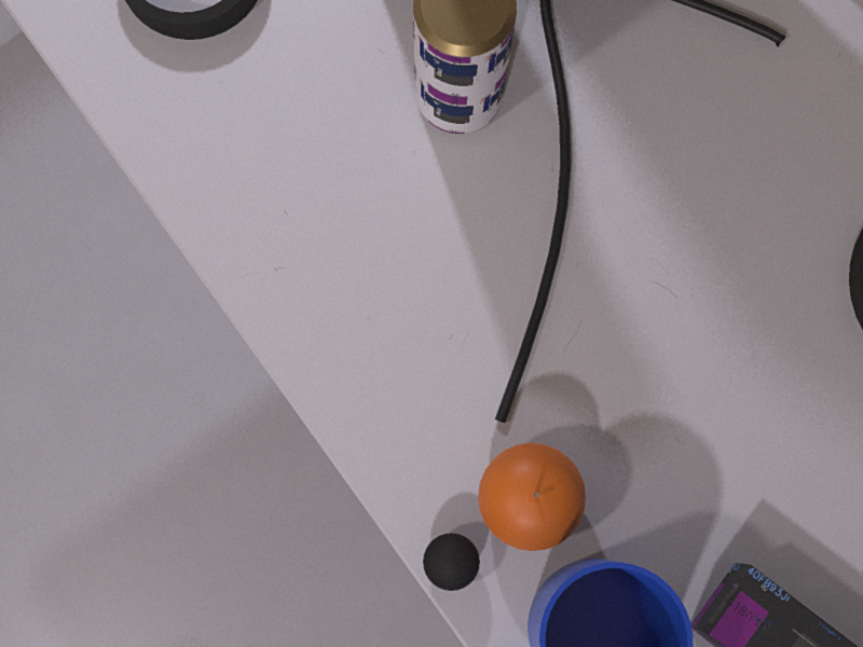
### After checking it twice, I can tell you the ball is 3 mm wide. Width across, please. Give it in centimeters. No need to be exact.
About 3cm, going by the photo. Is 3 mm a typo?

